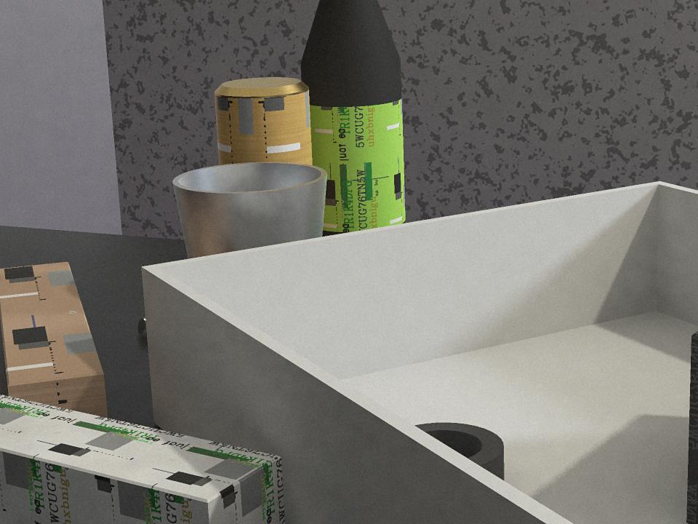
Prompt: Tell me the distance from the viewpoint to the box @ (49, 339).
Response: 64.6 centimetres

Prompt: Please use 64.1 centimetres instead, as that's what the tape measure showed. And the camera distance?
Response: 64.1 centimetres

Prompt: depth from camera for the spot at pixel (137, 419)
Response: 64 centimetres

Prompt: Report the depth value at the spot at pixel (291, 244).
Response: 64.3 centimetres

